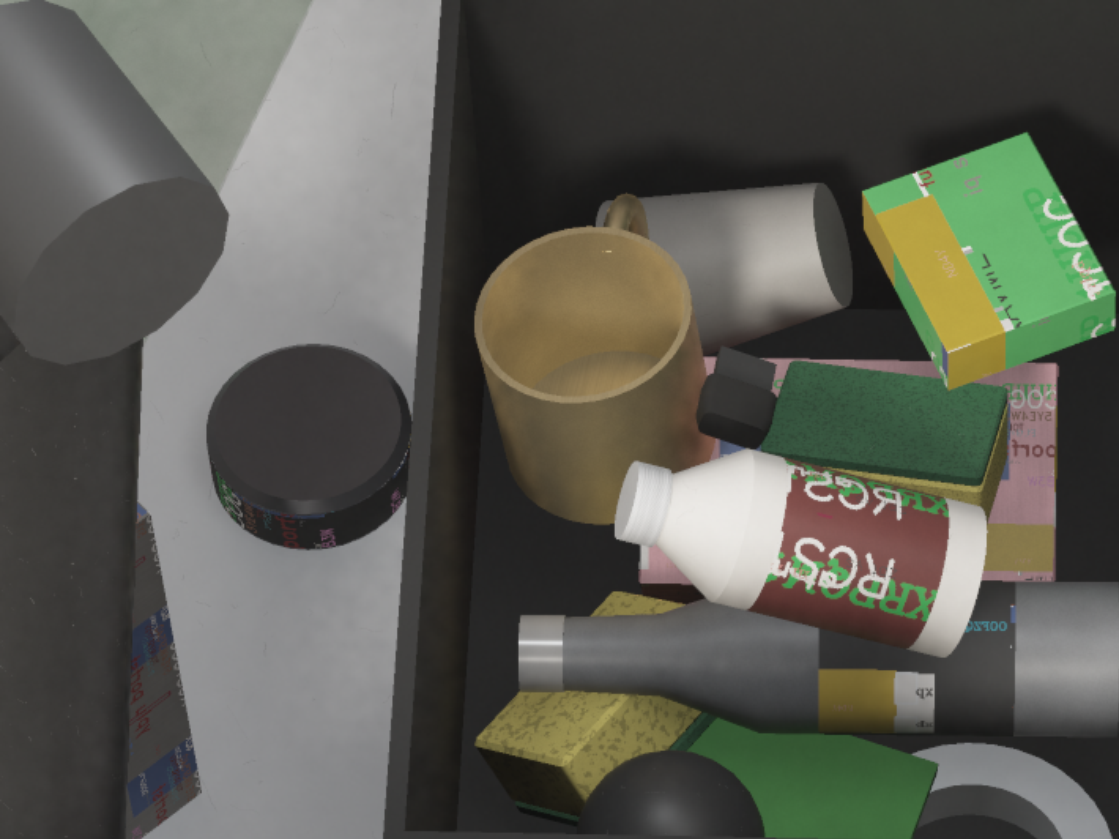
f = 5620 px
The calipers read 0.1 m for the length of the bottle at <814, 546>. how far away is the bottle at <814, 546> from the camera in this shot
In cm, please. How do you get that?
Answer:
Actual size = 10.0 cm (your figure)
Endpoints: (620, 498), (977, 586)
Apparent size = √((977 − 620)² + (586 − 498)²) = 368 px
Distance = focal length × actual size ÷ apparent size = 5620 × 10.0 ÷ 368 = 152.7 cm
